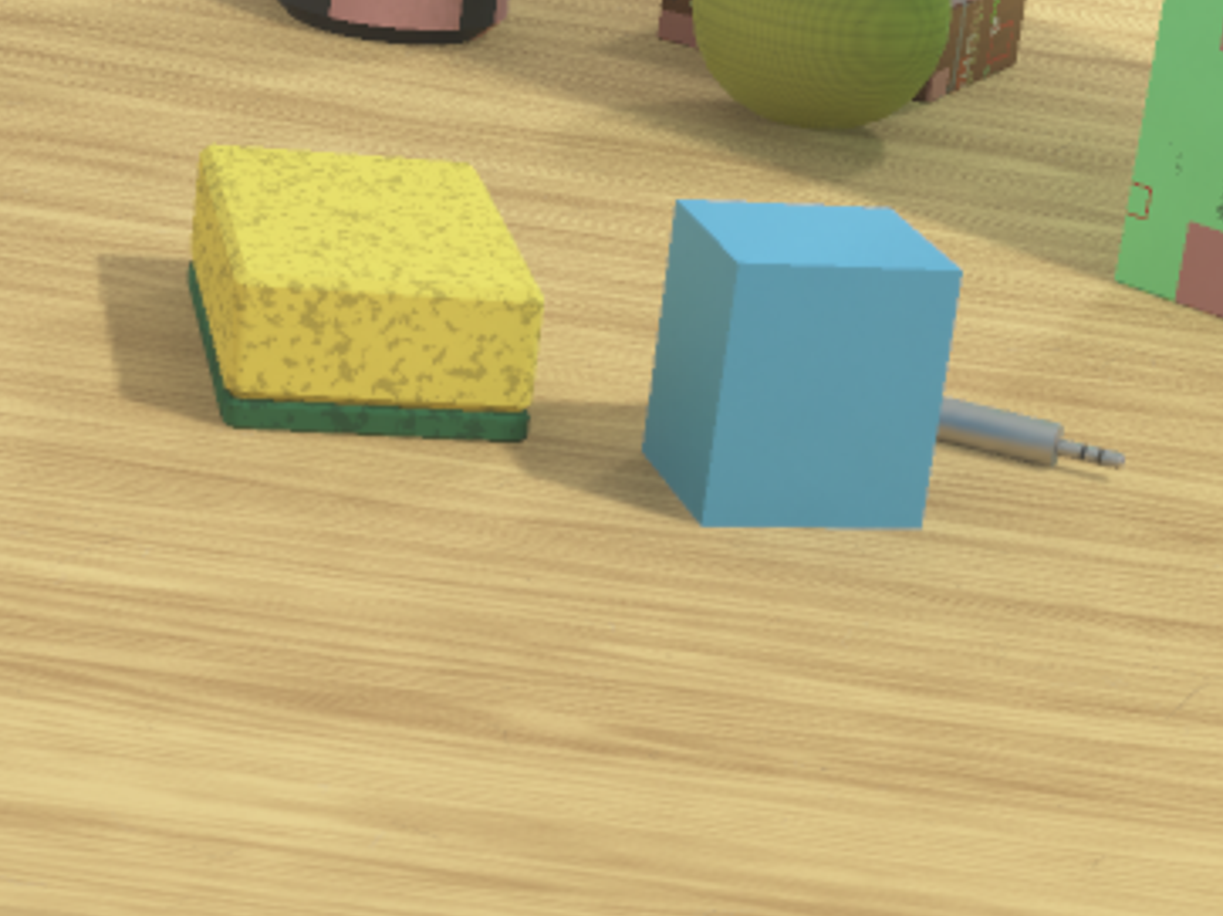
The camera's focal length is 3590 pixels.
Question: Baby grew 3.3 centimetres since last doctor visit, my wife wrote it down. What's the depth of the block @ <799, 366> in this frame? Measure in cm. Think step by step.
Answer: Actual span ≈ 5.7 cm
Edge pixels: (655, 348), (943, 387)
Span in pixels = √((943 − 655)² + (387 − 348)²) = 291 px
Depth = focal length × actual span ÷ span in pixels = 3590 × 5.7 ÷ 291 = 70.3 cm
